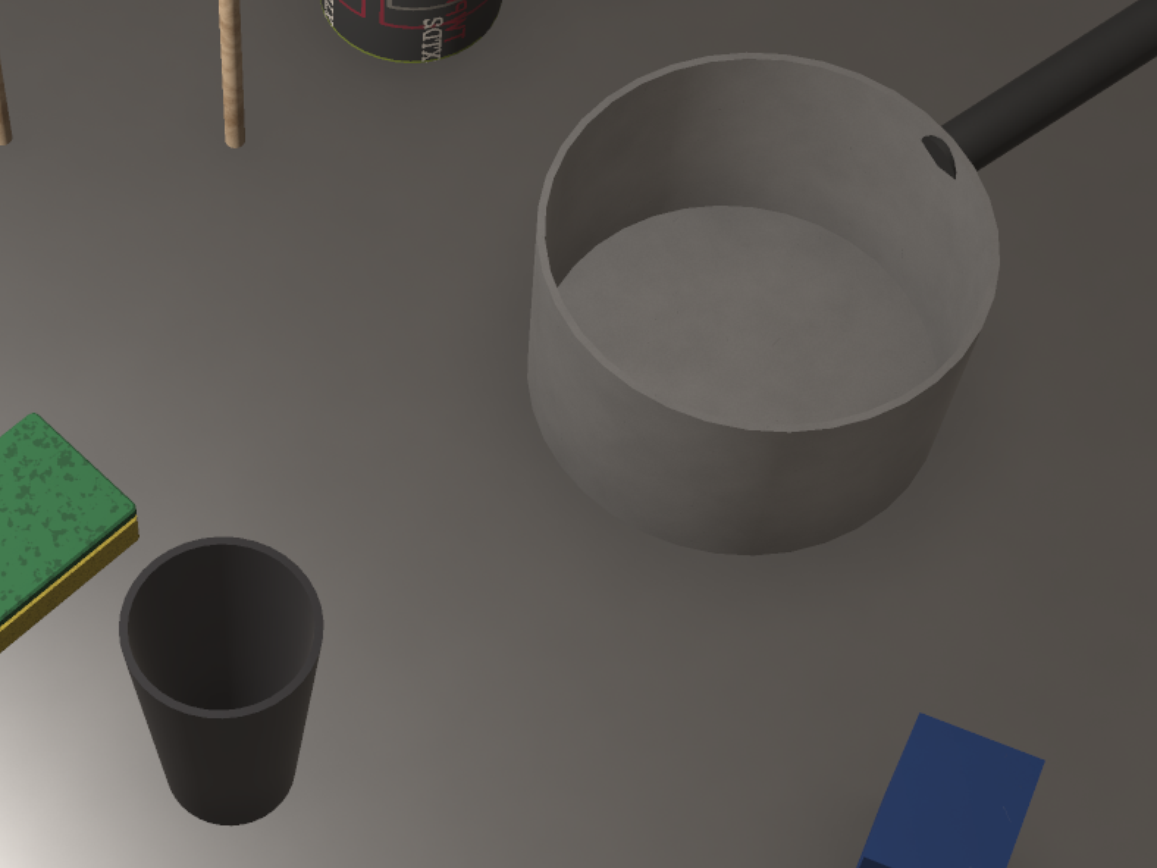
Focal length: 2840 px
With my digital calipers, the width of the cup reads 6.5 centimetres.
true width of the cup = 6.5 centimetres
